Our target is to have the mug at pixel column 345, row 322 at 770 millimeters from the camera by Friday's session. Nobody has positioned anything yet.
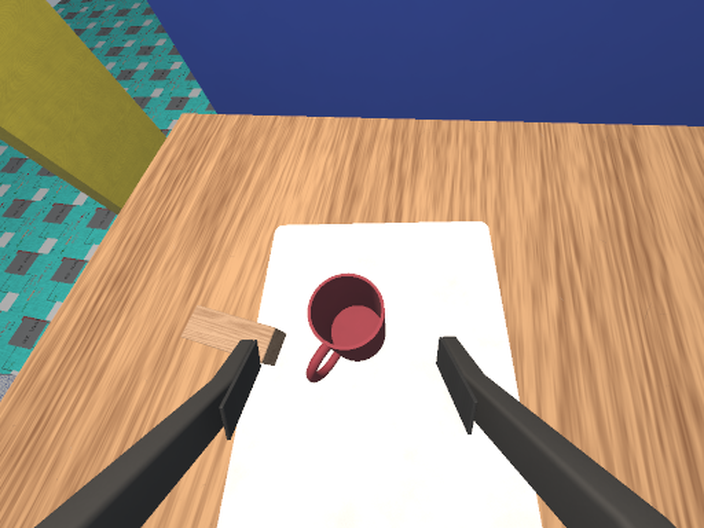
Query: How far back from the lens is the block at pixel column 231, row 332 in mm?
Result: 321
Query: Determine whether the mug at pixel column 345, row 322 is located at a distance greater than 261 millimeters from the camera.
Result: yes
